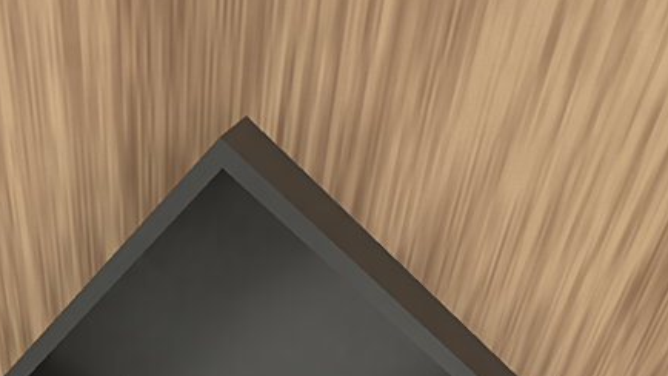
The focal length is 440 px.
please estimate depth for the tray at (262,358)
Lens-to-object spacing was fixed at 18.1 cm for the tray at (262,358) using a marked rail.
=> 18.1 cm
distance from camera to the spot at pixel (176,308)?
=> Roughly 17.4 cm
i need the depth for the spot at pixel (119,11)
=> Roughly 14.5 cm
